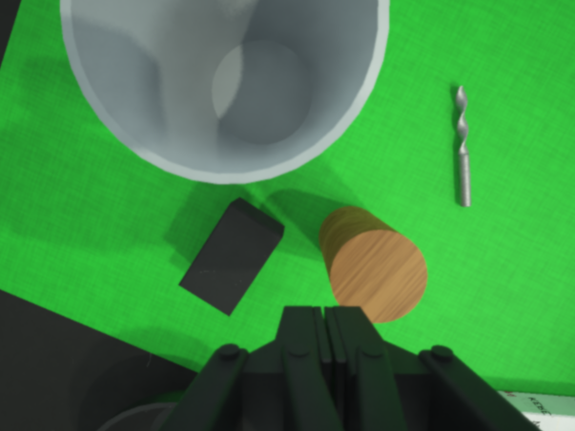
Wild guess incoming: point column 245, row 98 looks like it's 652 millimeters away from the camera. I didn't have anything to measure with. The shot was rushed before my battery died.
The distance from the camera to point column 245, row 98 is 198 millimeters.
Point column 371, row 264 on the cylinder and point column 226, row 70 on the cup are 136 millimeters apart.
